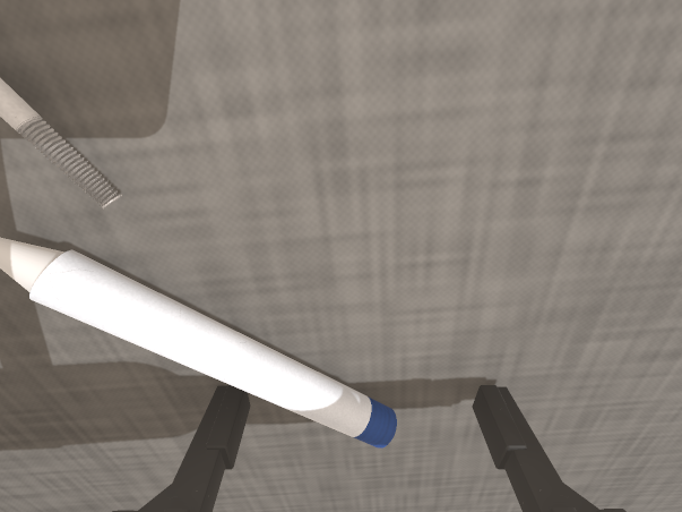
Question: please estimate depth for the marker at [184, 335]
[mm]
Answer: Roughly 95 mm

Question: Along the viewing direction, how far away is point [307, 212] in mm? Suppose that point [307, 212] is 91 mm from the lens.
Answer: 91 mm

